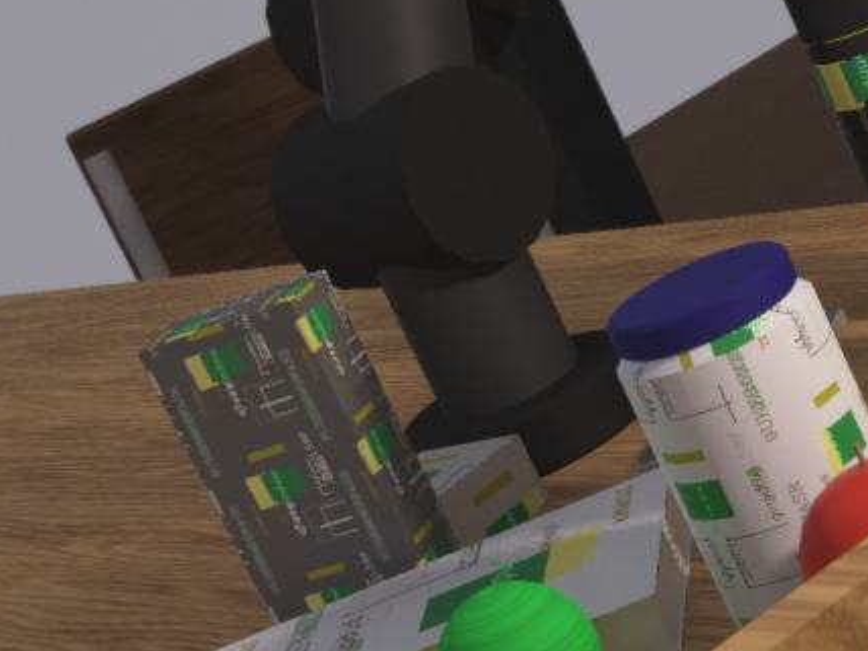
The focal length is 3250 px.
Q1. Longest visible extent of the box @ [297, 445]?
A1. 0.15 metres.

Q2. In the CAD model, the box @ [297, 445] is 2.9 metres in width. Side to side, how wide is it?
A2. It looks closer to 0.1 metres, so I'd double-check that 2.9 metres.

